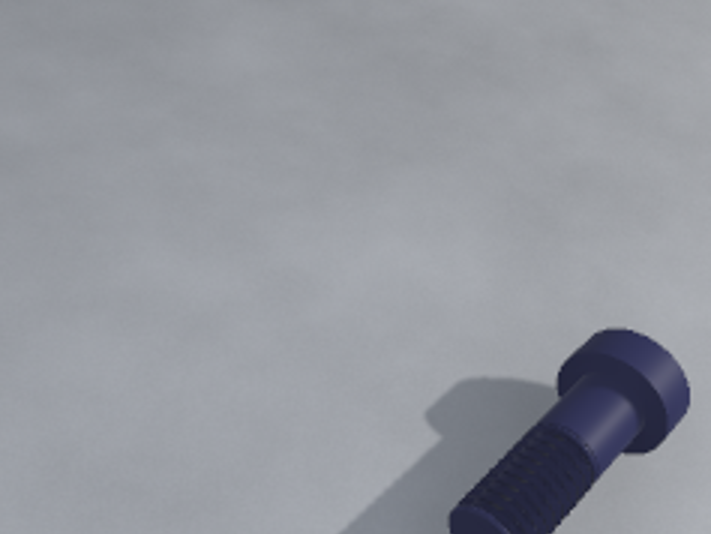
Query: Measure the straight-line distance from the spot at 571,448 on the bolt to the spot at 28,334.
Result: 11.6 cm
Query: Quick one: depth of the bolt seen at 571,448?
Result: 16.6 cm
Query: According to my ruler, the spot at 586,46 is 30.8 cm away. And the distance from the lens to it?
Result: 30.8 cm
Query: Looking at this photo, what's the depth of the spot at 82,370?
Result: 19 cm
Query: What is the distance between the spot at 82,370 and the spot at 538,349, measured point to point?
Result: 10.1 cm
